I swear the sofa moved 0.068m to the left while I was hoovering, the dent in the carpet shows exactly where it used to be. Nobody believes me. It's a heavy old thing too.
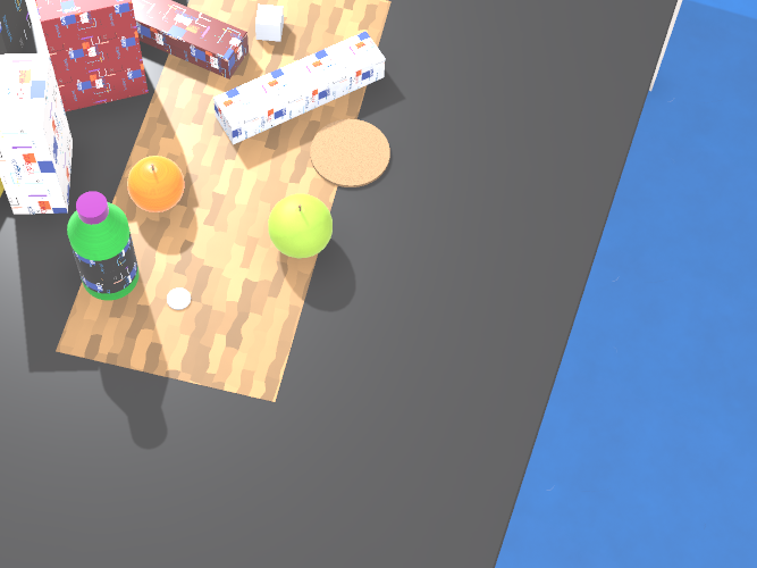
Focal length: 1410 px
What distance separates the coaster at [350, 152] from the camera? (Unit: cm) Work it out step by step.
Physical size ≈ 8.7 cm
Edge pixels: (310, 153), (389, 153)
Size in pixels = 389 - 310 = 79 px
Distance from the camera = focal length · physical size / size in pixels = 1410 · 8.7 / 79 = 155.3 cm
